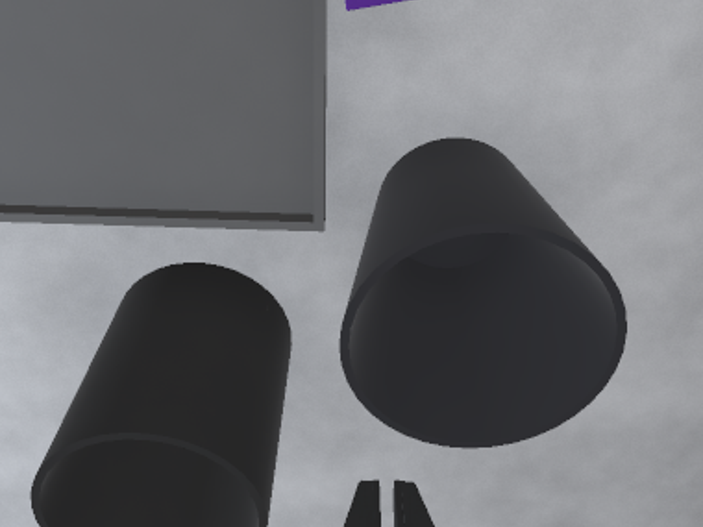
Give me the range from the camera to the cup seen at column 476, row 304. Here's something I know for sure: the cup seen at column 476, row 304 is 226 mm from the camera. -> Using the given value, 226 mm.
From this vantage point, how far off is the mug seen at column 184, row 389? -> Depth: 193 mm.
